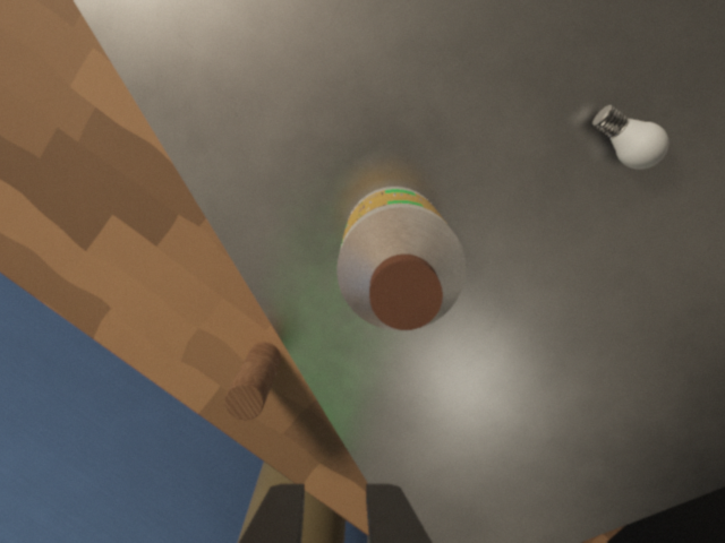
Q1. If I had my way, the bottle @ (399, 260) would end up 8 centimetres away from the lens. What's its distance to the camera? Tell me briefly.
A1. 22.8 centimetres or so.

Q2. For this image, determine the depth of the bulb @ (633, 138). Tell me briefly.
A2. Estimated at 32.6 centimetres.

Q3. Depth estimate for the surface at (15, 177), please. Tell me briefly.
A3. Depth: 36 centimetres.

